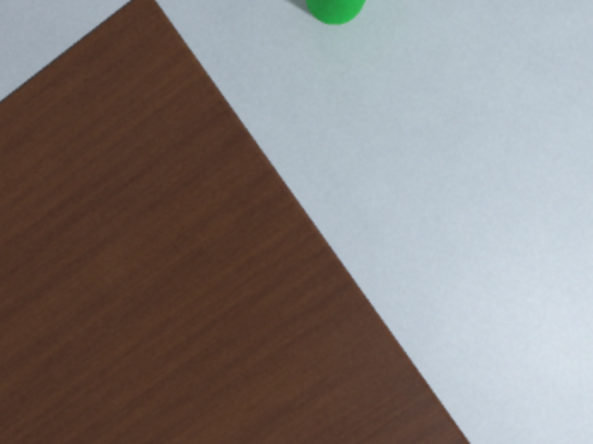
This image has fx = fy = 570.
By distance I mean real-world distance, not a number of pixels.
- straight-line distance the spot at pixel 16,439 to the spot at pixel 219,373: 8.7 centimeters
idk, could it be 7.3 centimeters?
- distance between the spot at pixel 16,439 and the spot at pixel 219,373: 8.7 centimeters
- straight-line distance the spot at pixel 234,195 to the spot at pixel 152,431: 9.8 centimeters
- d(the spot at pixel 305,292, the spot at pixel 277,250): 1.9 centimeters
